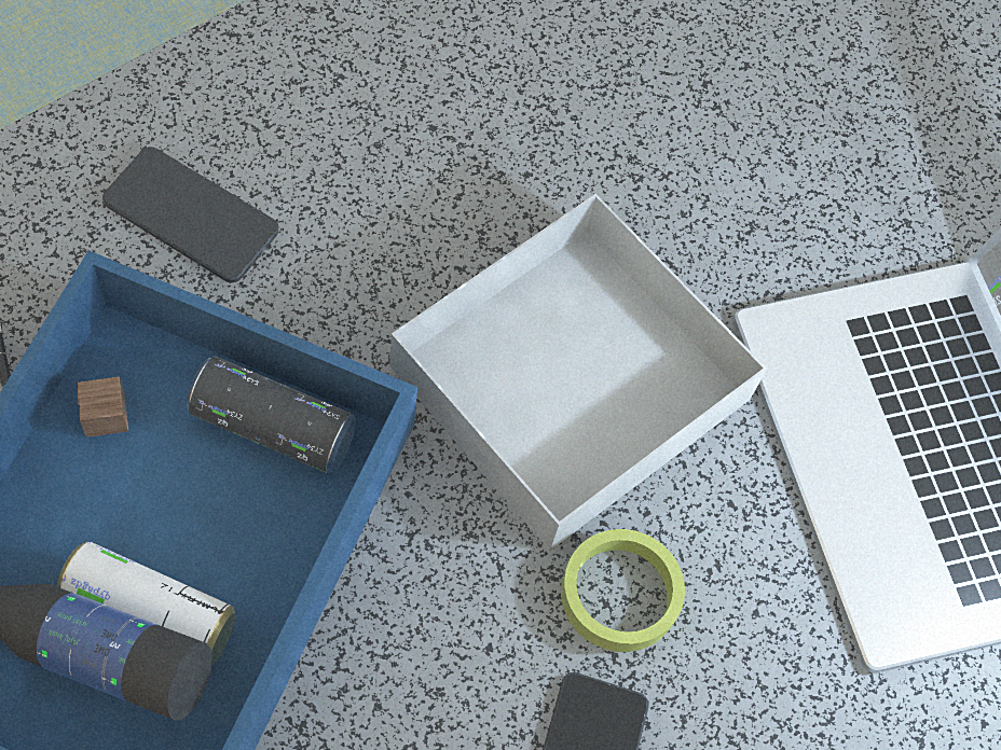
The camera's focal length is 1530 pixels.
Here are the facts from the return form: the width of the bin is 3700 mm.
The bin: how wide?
Roughly 236 mm. The 3700 mm figure must have the wrong number or unit.
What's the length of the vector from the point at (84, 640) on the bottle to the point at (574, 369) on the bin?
477 mm.
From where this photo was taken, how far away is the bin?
1306 mm.
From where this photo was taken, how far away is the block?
1253 mm.
